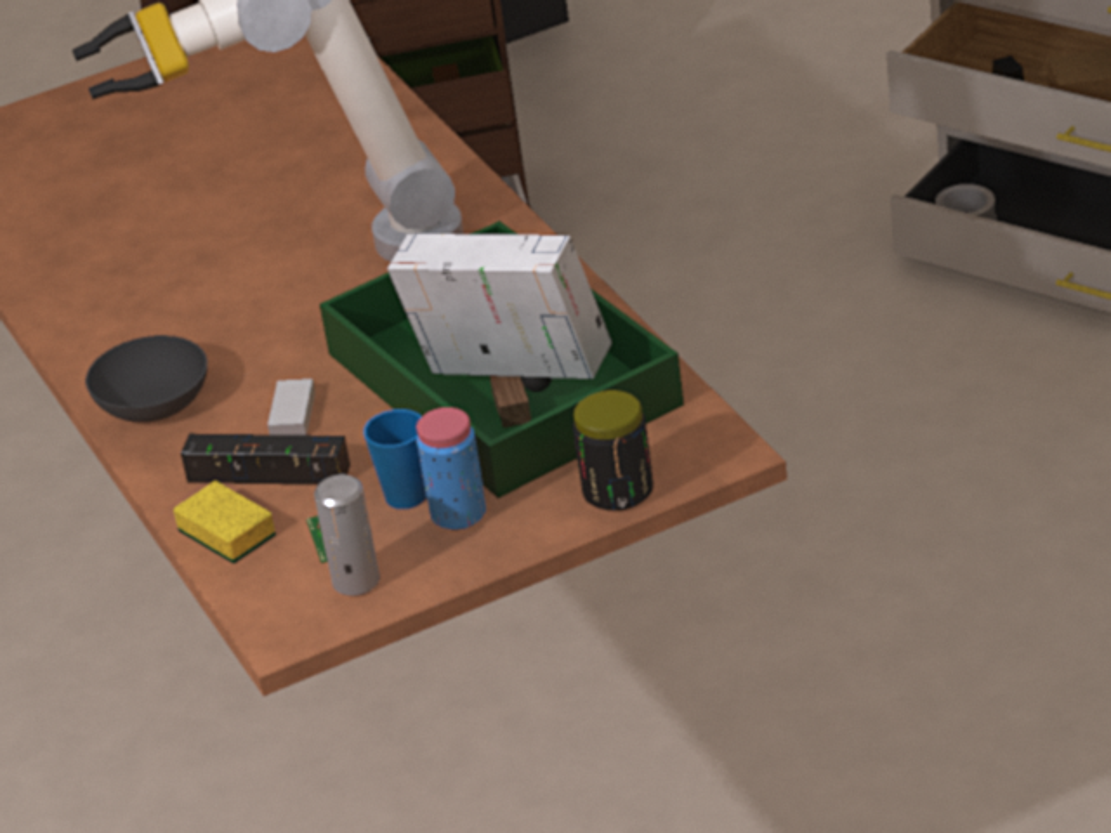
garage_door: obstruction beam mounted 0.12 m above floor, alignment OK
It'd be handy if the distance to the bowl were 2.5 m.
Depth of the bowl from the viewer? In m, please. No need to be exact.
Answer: Approximately 4 m.
